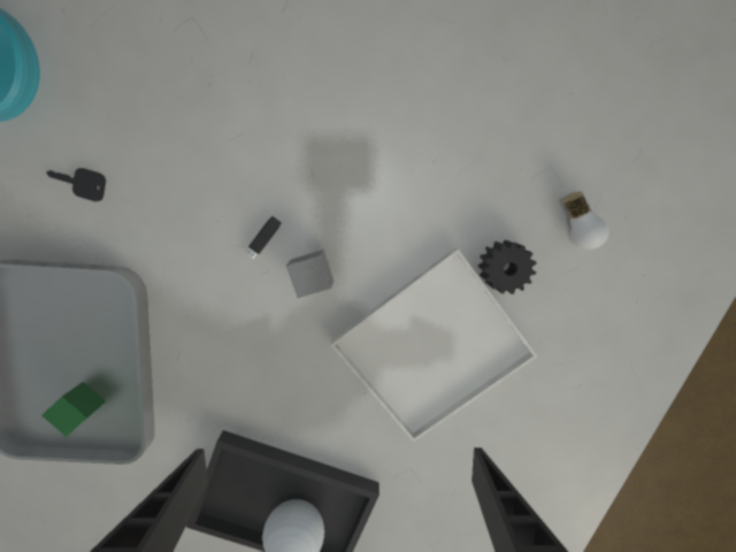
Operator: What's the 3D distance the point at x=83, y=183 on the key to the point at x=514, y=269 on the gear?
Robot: approximately 37.2 centimeters
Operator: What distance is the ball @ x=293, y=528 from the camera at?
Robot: approximately 36.5 centimeters
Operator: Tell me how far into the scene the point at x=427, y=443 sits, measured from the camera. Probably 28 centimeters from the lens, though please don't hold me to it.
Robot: approximately 40.3 centimeters
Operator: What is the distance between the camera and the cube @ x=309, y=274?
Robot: approximately 33.4 centimeters
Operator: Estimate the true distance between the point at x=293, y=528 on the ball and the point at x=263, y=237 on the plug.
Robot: approximately 26 centimeters
